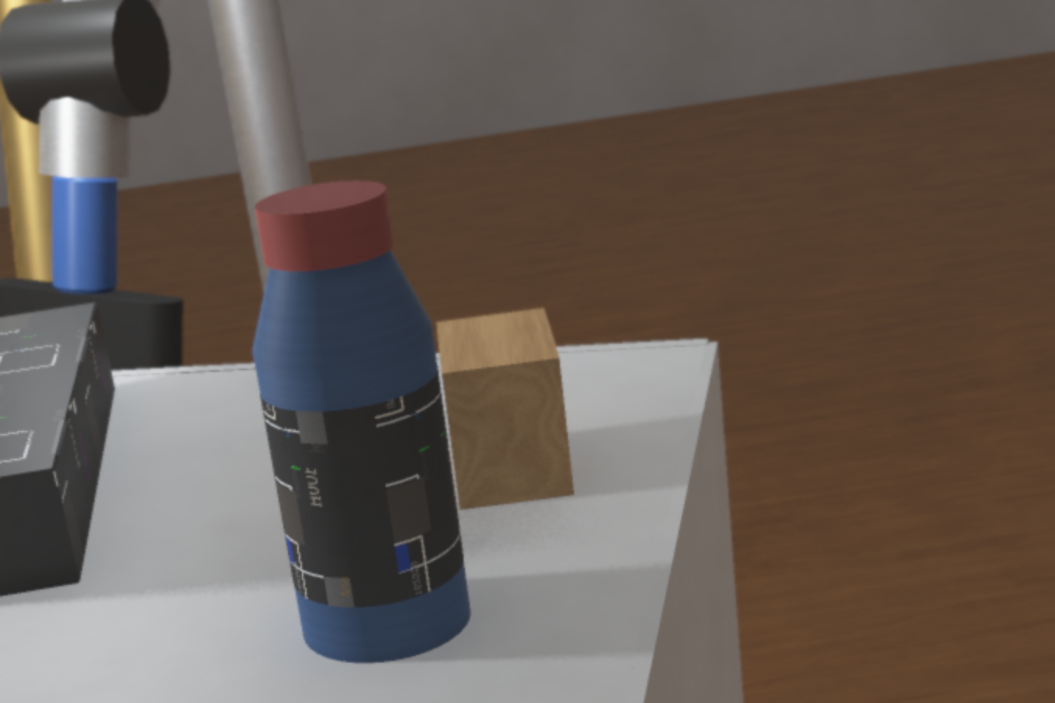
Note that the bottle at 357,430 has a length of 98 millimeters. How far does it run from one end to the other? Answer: 98 millimeters
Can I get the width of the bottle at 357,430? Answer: 35 millimeters
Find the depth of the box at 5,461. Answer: 400 millimeters
